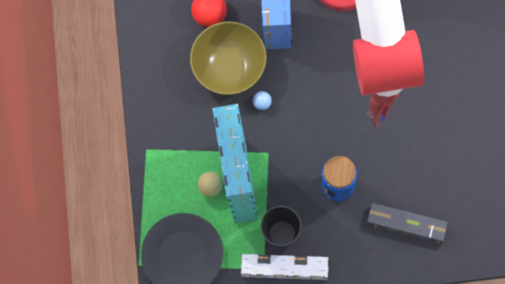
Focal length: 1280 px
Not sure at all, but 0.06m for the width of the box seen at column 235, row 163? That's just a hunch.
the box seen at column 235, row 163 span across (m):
0.05
